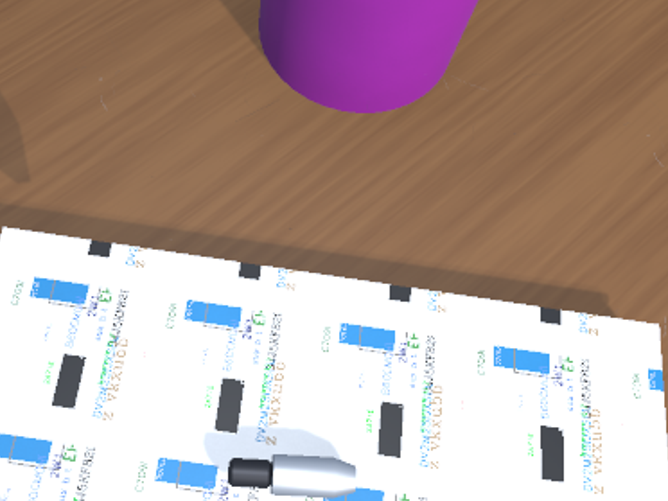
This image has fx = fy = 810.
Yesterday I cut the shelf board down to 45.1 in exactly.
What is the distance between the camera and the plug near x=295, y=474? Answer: Around 10 in
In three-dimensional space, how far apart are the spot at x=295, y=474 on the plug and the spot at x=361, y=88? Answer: Around 6 in
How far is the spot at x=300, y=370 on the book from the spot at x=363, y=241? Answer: Around 2.5 in
